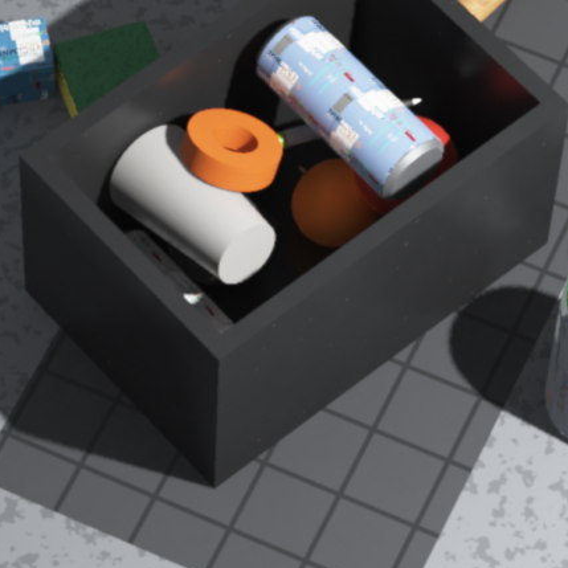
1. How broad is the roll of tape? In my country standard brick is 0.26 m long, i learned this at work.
Width-wise, the roll of tape comes in at 0.06 m.
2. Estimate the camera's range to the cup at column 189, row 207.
The cup at column 189, row 207 has a depth from the camera of 2.6 m.
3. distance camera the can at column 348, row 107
The can at column 348, row 107 sits 2.59 m from the camera.
